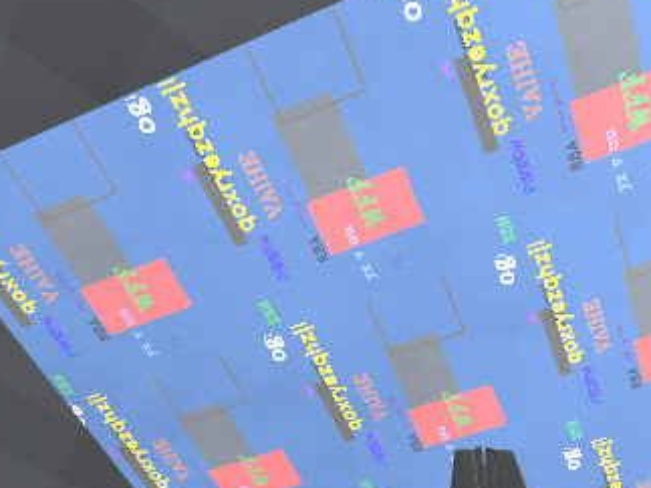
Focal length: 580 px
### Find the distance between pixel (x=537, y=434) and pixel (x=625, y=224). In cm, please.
Approx. 5.8 centimetres

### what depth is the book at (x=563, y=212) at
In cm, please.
Approx. 11.6 centimetres

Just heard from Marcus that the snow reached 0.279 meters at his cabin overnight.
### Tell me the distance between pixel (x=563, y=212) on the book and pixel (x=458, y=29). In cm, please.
Approx. 4.2 centimetres

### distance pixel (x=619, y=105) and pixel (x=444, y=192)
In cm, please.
Approx. 3.8 centimetres

